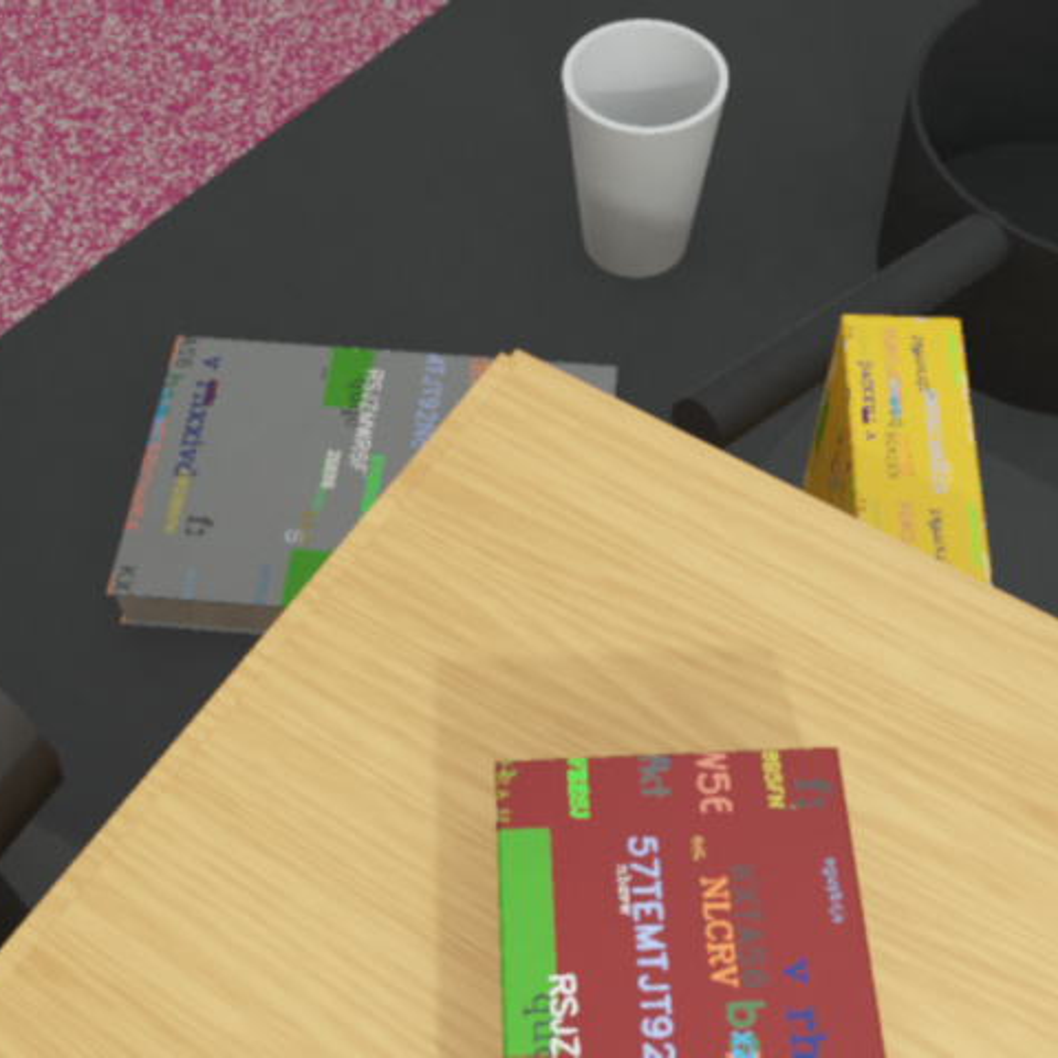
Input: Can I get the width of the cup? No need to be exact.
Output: roughly 6 cm
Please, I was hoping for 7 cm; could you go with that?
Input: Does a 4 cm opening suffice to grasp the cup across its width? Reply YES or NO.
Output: NO
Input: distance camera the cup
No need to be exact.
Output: roughly 65 cm
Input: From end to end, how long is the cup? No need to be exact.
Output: roughly 11 cm
